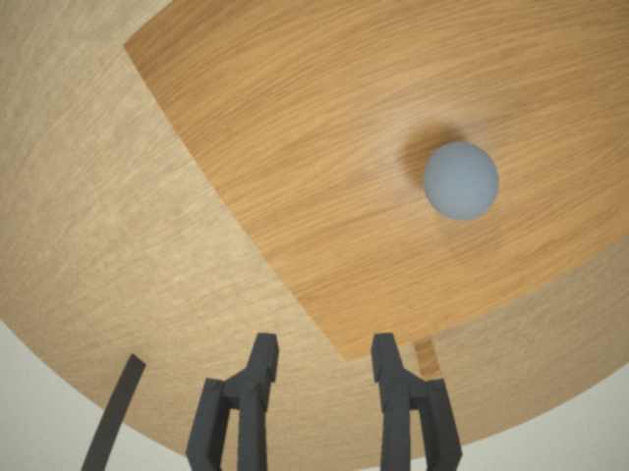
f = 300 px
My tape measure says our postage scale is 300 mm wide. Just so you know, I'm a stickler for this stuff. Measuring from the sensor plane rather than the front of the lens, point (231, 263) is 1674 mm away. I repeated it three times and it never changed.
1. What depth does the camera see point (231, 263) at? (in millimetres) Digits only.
1674
